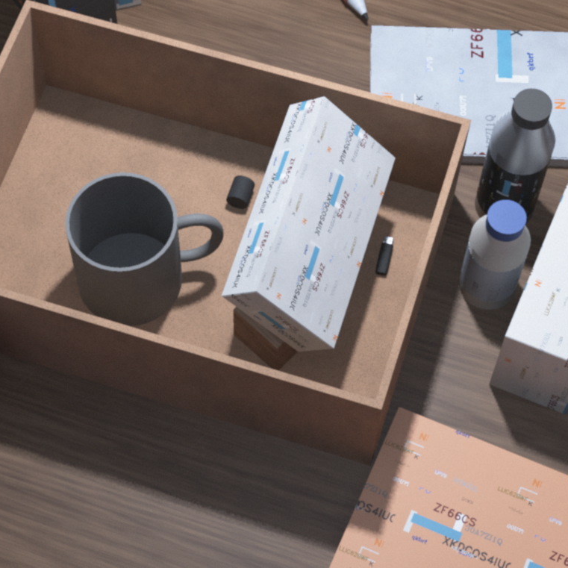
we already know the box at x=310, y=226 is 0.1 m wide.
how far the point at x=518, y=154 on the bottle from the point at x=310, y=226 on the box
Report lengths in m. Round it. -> 0.2 m
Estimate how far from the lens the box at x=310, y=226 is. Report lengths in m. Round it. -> 1.3 m
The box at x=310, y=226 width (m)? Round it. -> 0.1 m
